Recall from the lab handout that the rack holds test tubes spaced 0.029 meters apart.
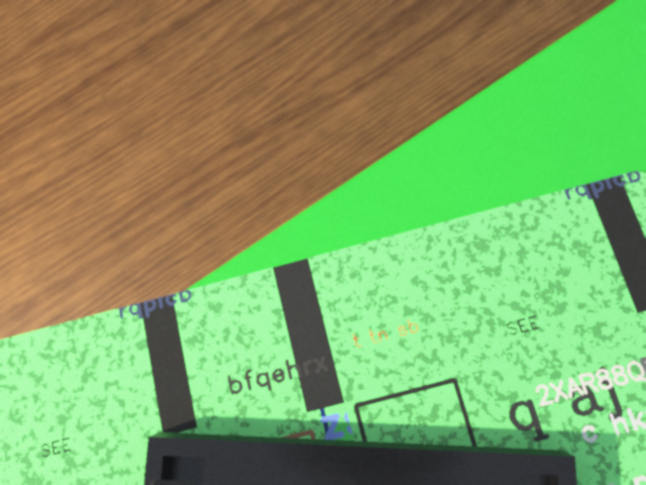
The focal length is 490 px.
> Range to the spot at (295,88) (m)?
About 1.083 meters from the camera.
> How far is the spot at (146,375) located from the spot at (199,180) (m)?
Just about 0.866 meters.
